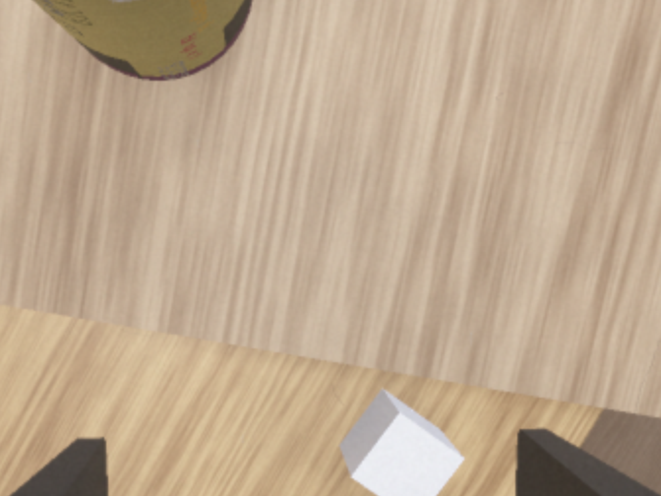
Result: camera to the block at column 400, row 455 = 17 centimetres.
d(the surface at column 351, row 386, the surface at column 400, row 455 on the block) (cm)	2.6
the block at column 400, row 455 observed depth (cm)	17
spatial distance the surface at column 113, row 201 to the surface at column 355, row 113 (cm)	6.6
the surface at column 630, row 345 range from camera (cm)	19.7
